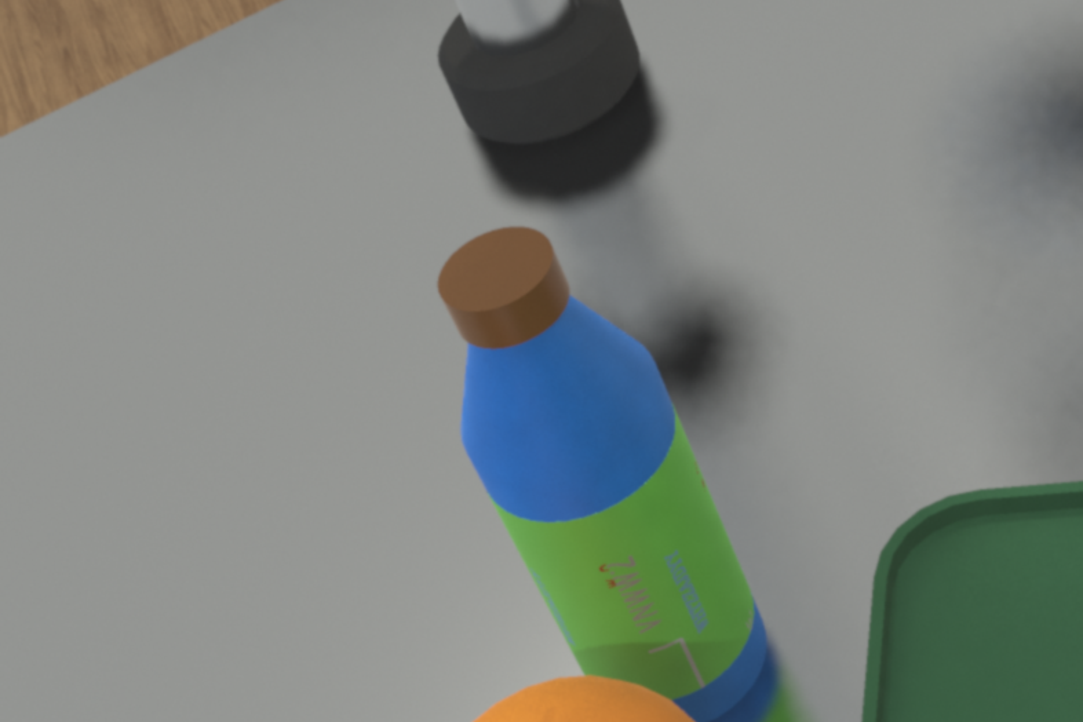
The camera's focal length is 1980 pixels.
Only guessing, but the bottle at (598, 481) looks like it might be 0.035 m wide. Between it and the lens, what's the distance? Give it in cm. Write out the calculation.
Actual span ≈ 5.2 cm
Endpoints: (505, 523), (684, 433)
Apparent span = √((684 - 505)² + (523 - 433)²) = 200 px
Depth = focal length × actual span / apparent span = 1980 × 5.2 / 200 = 51.5 cm
